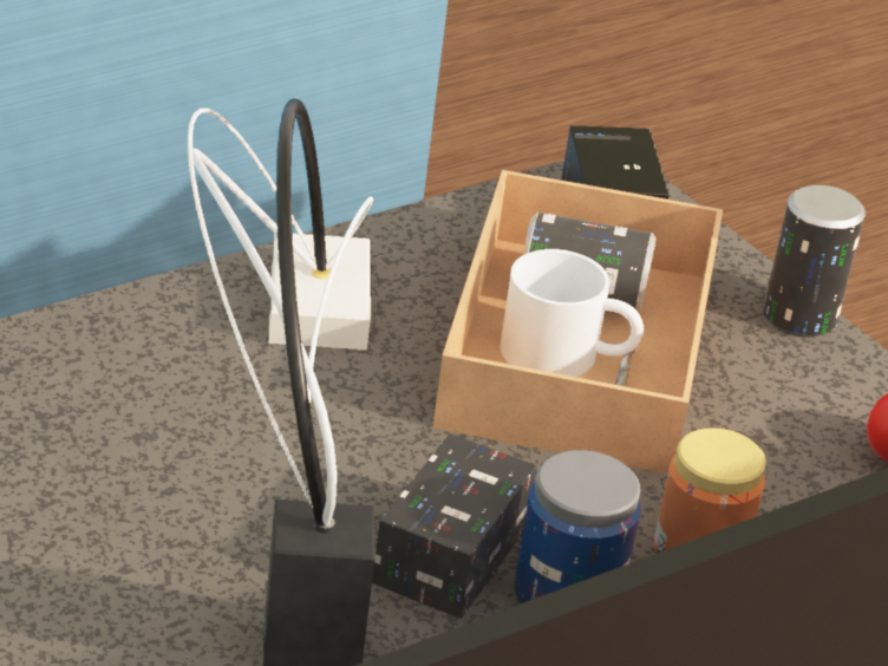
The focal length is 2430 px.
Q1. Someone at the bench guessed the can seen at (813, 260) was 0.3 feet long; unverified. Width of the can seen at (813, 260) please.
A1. 0.2 feet

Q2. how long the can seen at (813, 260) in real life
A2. 0.4 feet

